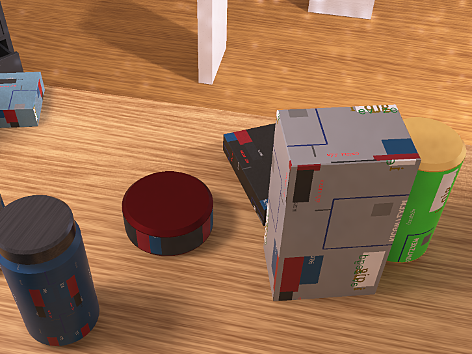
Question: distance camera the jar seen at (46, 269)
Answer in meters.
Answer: 0.419

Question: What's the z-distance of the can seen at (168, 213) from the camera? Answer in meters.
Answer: 0.548

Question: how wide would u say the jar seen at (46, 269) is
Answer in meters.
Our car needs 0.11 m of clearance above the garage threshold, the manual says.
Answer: 0.058

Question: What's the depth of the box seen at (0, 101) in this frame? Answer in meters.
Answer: 0.669

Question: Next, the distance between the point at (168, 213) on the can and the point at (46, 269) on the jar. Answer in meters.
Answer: 0.154

